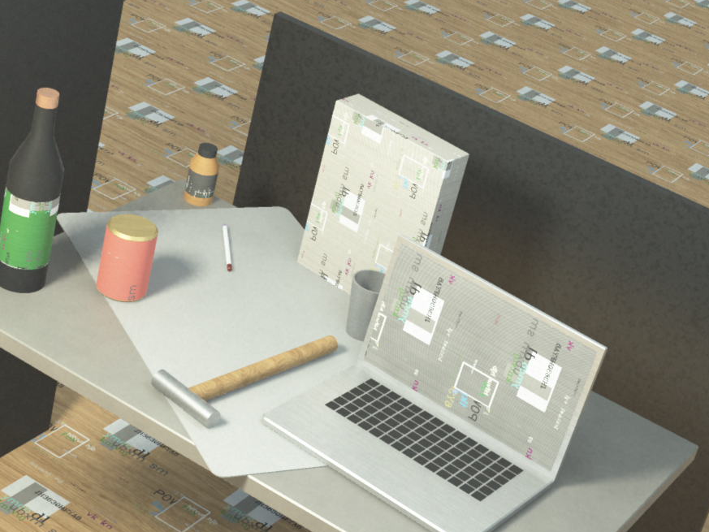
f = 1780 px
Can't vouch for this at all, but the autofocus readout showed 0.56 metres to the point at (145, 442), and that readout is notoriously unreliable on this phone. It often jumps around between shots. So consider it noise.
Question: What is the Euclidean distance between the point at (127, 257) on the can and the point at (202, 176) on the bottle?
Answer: Measured in 3D, the distance from the point at (127, 257) on the can to the point at (202, 176) on the bottle is 0.36 metres.

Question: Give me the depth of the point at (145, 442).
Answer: The range from the camera to the point at (145, 442) is 3.37 metres.

